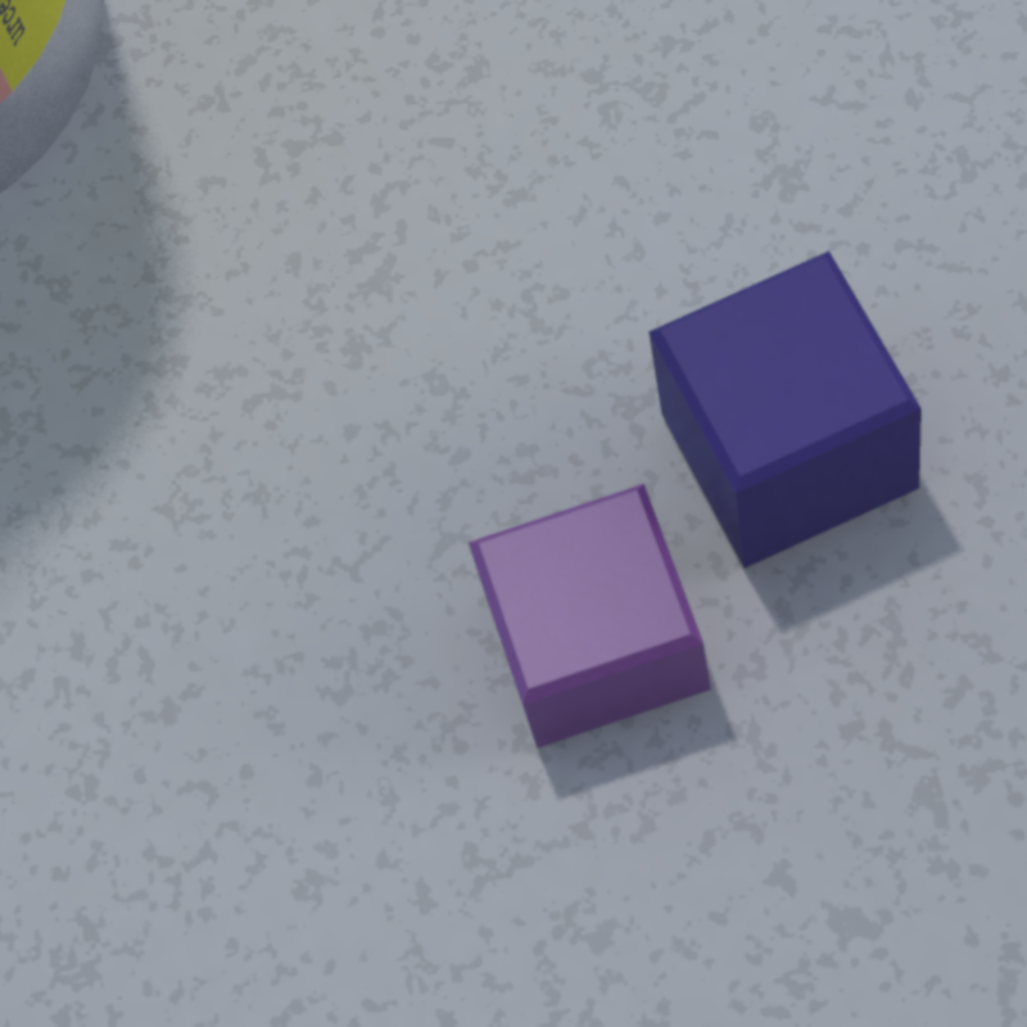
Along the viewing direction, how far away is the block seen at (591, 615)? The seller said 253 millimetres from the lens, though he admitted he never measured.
314 millimetres.
